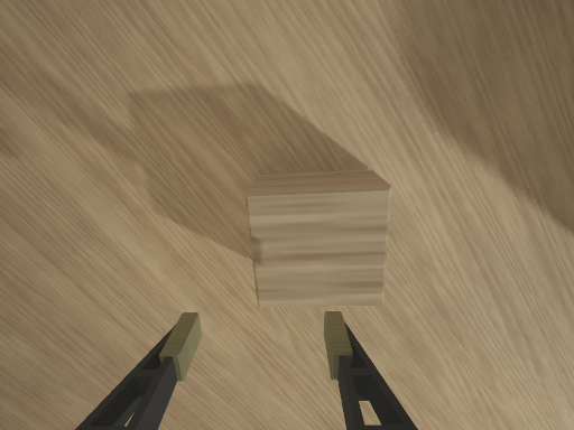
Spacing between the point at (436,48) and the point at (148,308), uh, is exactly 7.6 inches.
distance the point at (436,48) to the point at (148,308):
7.6 inches.
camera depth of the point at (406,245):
5.4 inches.
